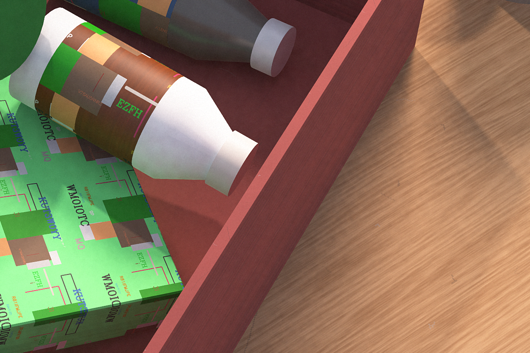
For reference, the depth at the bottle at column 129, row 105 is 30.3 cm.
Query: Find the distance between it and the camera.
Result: 30.3 cm.
